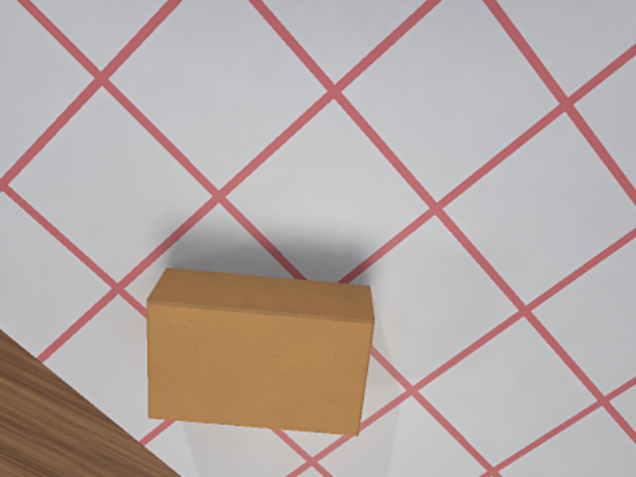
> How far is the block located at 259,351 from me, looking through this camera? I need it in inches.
7.9
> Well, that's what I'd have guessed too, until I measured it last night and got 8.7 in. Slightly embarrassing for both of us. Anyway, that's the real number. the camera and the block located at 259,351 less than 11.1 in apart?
yes
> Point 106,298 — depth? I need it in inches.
9.8
